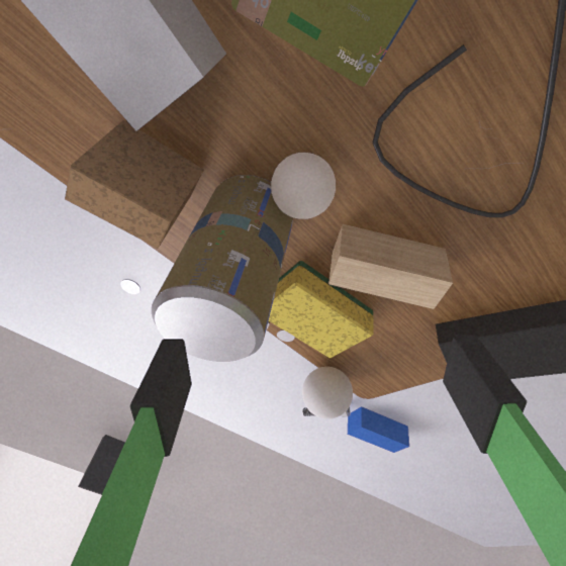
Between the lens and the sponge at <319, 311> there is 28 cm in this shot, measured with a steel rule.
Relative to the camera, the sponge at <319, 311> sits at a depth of 28 cm.
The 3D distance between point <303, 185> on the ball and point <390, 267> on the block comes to 7.7 cm.
